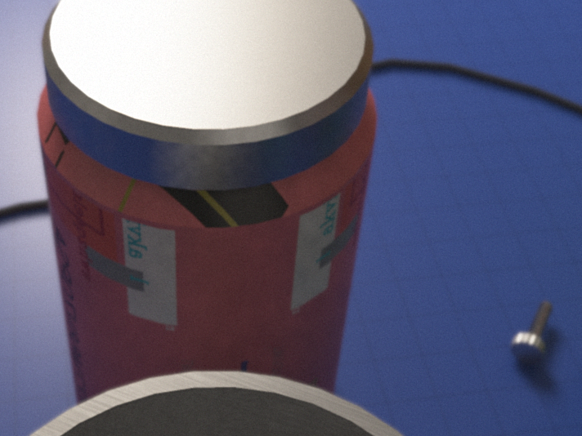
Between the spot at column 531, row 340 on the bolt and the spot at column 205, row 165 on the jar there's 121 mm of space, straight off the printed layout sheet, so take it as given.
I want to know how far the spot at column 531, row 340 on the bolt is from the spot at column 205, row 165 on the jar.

121 mm

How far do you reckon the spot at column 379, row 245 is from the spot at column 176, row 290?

114 mm

